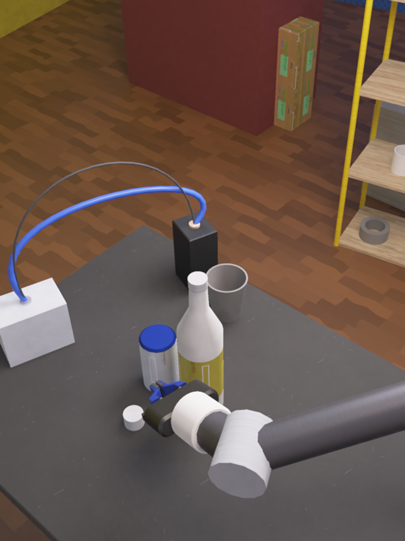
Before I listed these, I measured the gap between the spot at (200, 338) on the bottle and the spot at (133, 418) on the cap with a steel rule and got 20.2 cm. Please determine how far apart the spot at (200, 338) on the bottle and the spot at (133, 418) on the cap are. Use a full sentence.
The direct distance between the spot at (200, 338) on the bottle and the spot at (133, 418) on the cap works out to 20.2 cm.
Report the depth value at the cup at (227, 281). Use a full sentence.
In camera coordinates, the cup at (227, 281) has a depth of 134.4 cm.
